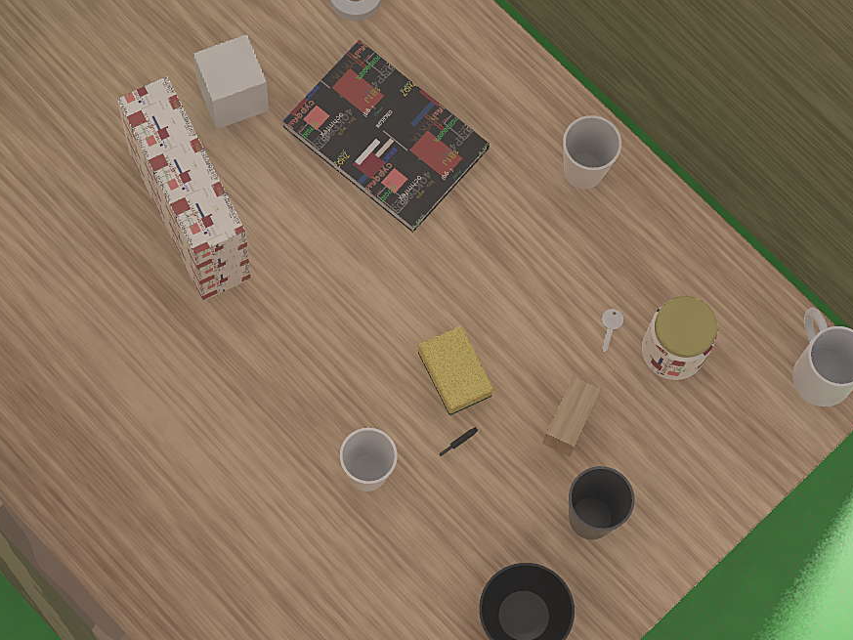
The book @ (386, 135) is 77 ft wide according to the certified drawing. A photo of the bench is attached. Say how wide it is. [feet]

About 0.5 ft, going by the photo. Is 77 ft a typo?

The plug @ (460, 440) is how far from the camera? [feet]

8.6 ft

